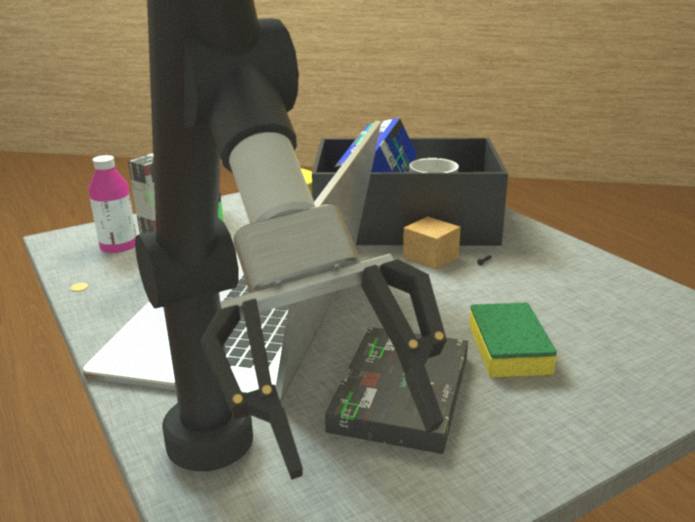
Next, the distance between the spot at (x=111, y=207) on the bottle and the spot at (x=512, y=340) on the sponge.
roughly 25.2 inches

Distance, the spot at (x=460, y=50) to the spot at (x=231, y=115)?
roughly 127.9 inches

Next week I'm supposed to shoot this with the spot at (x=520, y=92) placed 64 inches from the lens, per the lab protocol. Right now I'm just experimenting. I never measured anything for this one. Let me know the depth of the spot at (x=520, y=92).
roughly 136.9 inches

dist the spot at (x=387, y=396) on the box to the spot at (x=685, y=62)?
roughly 125.8 inches

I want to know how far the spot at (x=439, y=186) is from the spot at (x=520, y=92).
roughly 104.1 inches

